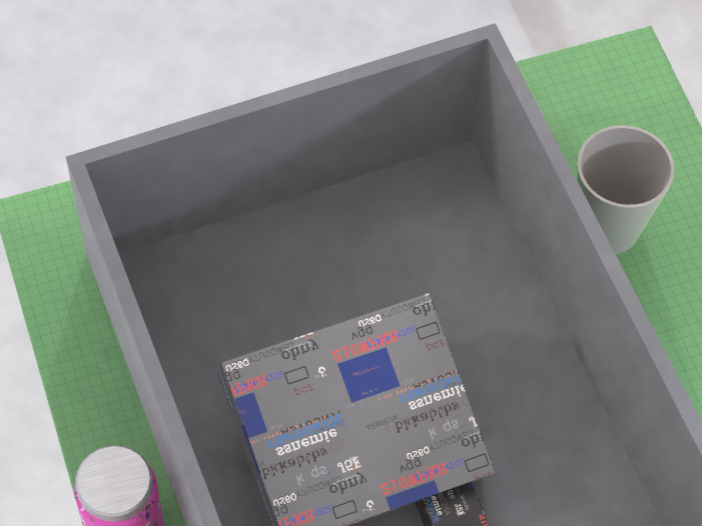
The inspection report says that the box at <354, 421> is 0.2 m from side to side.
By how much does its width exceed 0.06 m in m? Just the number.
0.14
